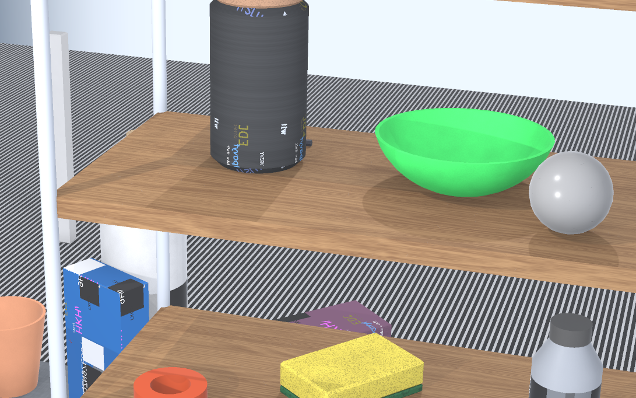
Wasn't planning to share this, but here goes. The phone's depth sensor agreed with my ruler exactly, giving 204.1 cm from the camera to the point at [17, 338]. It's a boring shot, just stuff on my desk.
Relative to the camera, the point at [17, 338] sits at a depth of 204.1 cm.
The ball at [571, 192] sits 128 cm from the camera.
